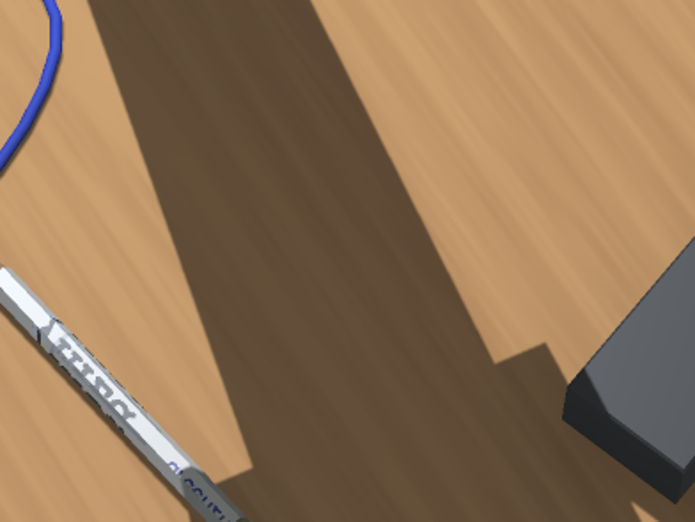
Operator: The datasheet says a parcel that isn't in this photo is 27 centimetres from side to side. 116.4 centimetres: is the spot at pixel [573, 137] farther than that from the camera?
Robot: no
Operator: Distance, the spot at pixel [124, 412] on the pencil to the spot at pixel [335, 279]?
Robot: around 7.5 centimetres
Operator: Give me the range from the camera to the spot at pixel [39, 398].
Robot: around 94.3 centimetres
